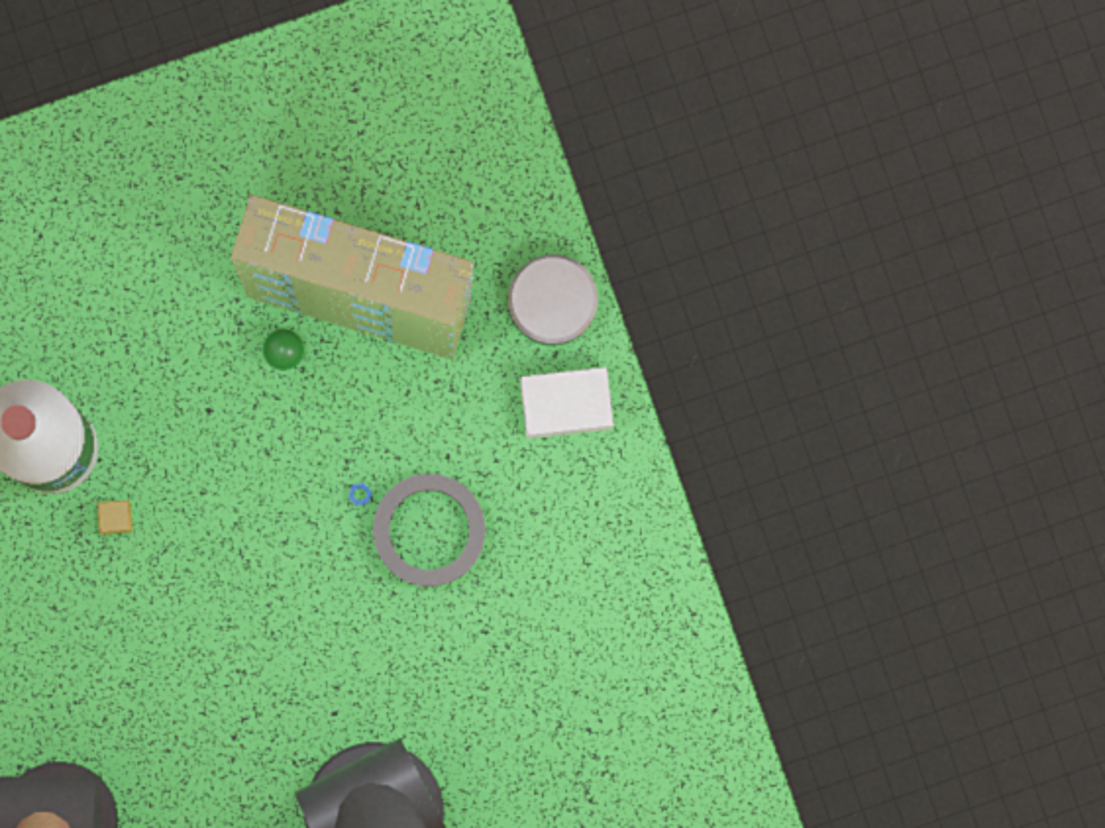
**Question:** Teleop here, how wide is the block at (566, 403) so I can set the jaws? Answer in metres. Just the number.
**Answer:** 0.06

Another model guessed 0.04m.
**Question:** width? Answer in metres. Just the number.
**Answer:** 0.06

